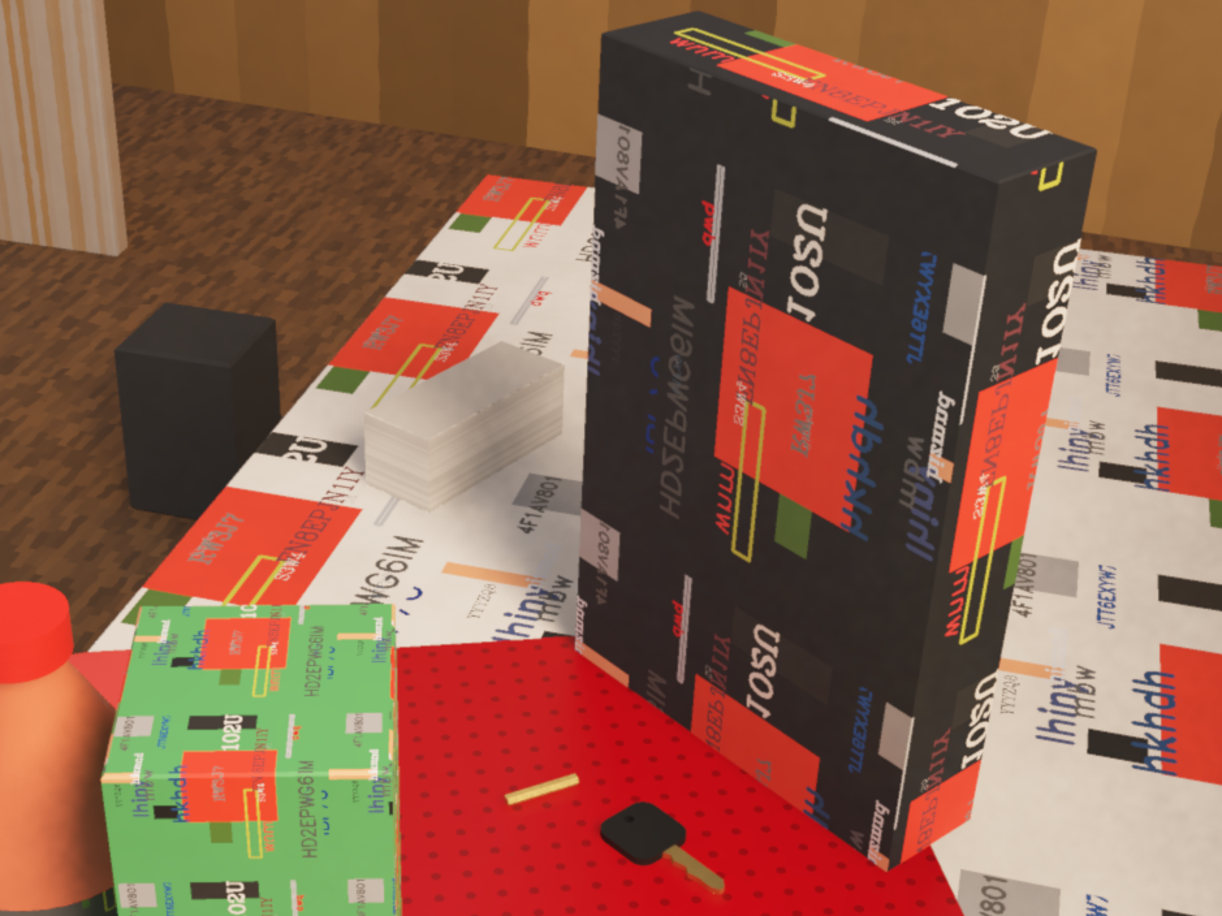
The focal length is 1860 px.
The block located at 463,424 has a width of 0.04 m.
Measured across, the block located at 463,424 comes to 0.04 m.
